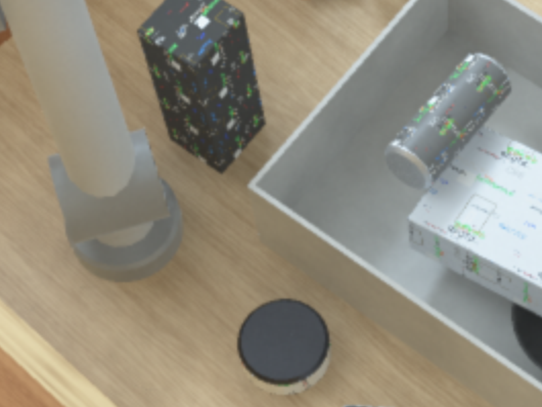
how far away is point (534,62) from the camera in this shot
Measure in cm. 173cm
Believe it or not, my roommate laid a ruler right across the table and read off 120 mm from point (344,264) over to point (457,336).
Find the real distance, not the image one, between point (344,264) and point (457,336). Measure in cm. 12cm
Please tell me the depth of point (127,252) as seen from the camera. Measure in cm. 161cm
